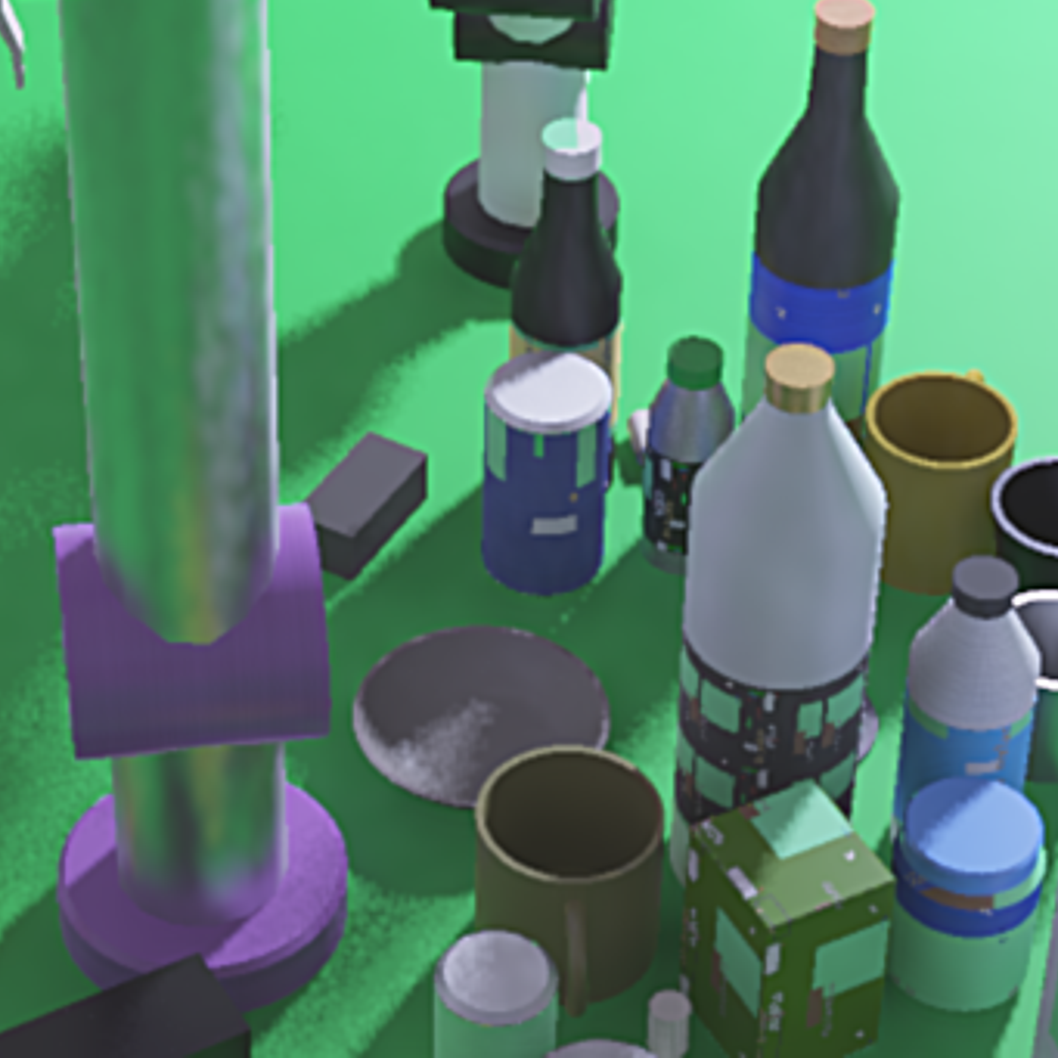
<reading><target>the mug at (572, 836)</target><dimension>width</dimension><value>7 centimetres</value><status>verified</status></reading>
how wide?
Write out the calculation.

Actual span: about 7.0 cm (as stated)
Answer: 7.0 cm
